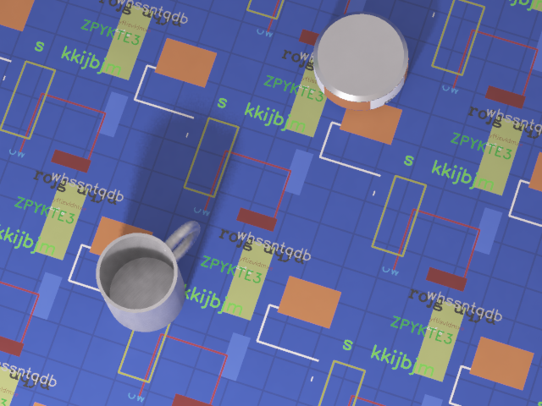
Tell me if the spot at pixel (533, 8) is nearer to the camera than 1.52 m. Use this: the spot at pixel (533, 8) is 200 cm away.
no
